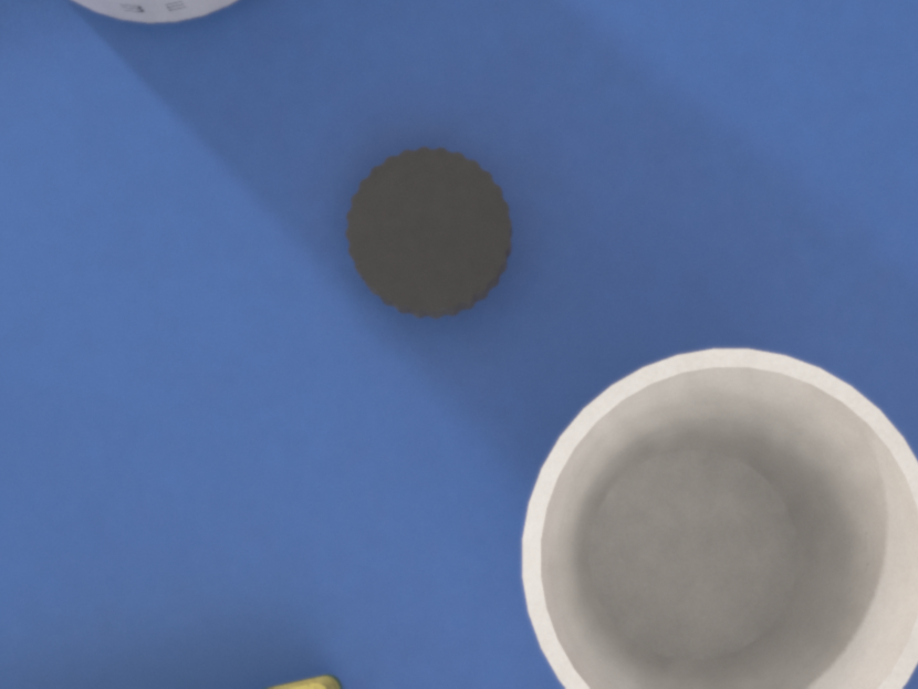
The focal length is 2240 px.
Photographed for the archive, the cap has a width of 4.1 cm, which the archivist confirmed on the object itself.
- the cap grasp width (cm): 4.1
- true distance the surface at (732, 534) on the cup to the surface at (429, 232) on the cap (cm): 10.7
